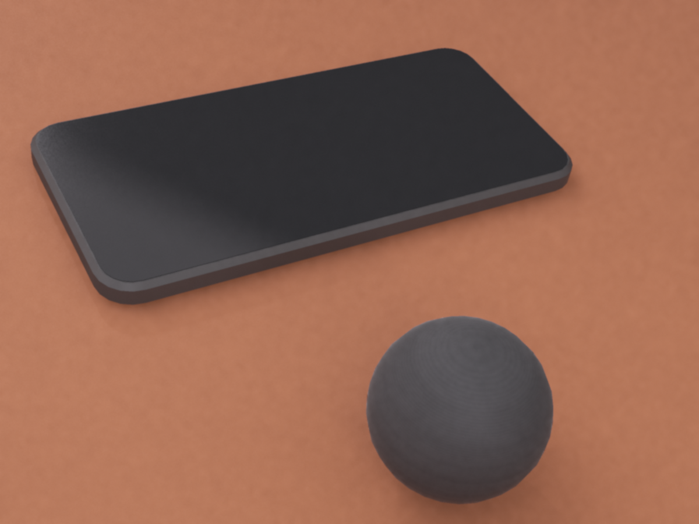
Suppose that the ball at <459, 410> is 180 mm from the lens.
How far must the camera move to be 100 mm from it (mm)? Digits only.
80
